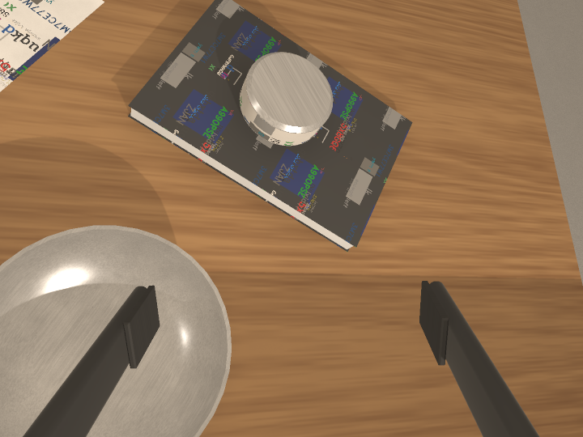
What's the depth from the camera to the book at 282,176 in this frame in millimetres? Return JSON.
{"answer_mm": 438}
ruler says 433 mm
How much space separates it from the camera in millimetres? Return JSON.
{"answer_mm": 433}
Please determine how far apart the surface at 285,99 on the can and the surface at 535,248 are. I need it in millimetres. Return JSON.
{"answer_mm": 339}
